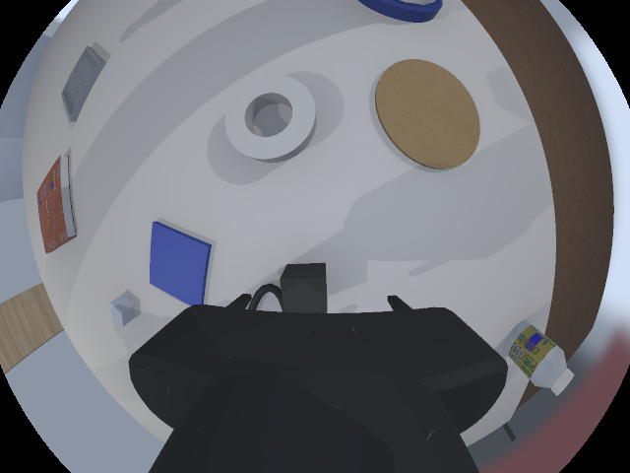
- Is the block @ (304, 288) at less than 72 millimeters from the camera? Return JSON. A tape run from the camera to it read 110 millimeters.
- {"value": false}
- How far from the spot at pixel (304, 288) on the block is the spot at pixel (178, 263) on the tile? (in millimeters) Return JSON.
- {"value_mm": 98}
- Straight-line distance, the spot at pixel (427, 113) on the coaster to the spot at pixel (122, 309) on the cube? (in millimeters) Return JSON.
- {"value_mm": 299}
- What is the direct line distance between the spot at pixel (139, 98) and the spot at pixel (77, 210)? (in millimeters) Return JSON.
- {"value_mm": 160}
